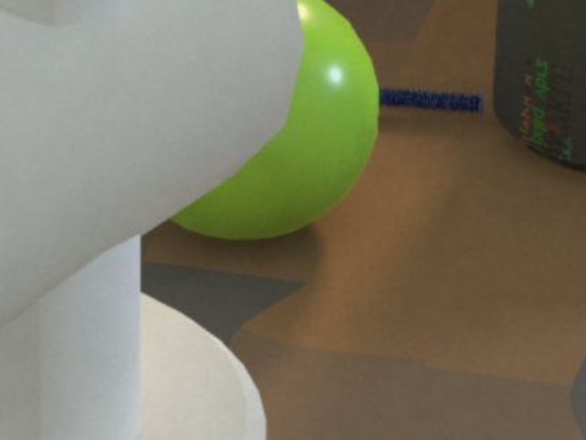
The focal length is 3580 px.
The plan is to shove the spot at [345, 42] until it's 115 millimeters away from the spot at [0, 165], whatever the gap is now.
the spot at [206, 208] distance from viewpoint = 853 millimeters
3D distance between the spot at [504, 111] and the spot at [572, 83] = 29 millimeters
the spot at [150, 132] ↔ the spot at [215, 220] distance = 171 millimeters
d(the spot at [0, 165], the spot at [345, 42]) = 217 millimeters
